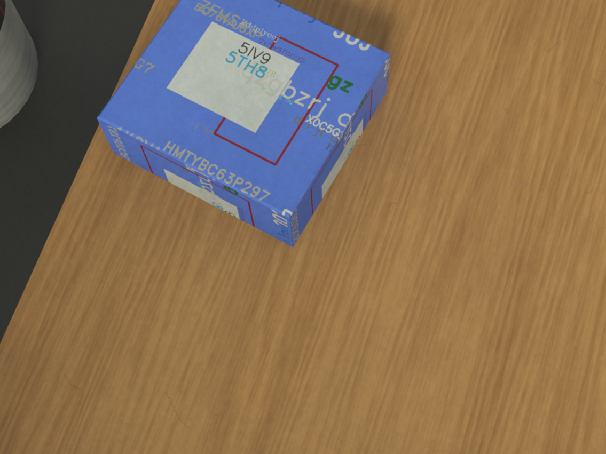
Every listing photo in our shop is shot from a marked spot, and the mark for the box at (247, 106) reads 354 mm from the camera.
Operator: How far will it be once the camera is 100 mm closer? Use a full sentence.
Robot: That comes to 254 mm.
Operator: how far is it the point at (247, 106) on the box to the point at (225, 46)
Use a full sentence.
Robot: A straight line from the point at (247, 106) on the box to the point at (225, 46) would be 26 mm long.
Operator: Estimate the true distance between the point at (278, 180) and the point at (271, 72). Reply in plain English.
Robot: Straight-line distance, the point at (278, 180) to the point at (271, 72): 42 mm.
